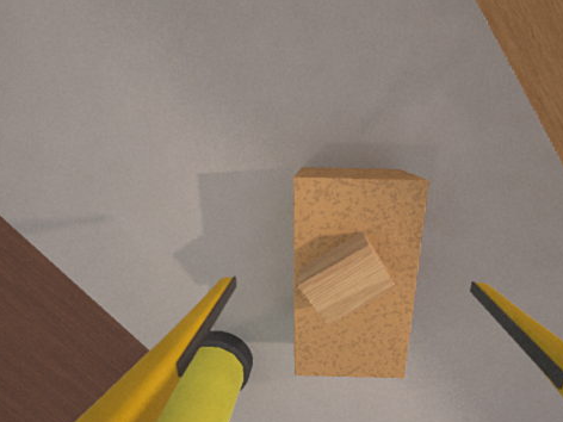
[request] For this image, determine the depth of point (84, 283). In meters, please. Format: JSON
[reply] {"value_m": 0.363}
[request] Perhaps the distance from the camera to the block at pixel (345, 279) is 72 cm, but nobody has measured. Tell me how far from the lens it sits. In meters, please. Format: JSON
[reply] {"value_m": 0.187}
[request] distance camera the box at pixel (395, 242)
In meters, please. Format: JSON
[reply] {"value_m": 0.202}
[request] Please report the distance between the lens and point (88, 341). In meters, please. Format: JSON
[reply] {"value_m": 1.543}
